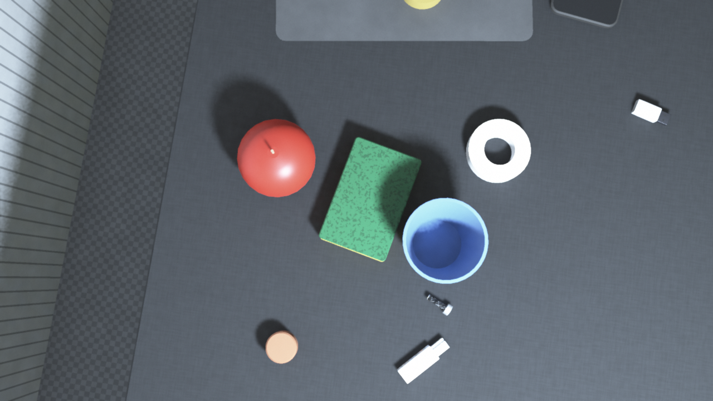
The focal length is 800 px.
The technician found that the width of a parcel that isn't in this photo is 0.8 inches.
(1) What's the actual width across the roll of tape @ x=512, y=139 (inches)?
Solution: 2.6 inches
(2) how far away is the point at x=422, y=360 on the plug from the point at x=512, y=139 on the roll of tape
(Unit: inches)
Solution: 9.5 inches
